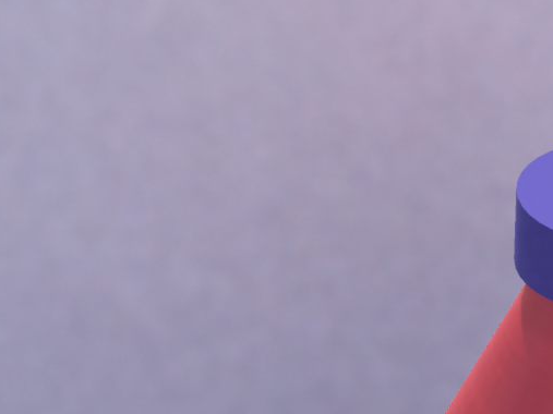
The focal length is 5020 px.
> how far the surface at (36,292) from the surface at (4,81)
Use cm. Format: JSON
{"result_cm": 4.5}
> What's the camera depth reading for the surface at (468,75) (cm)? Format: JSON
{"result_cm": 89}
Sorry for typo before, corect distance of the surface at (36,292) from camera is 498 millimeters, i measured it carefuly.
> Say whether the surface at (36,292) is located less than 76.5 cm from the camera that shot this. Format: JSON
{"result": true}
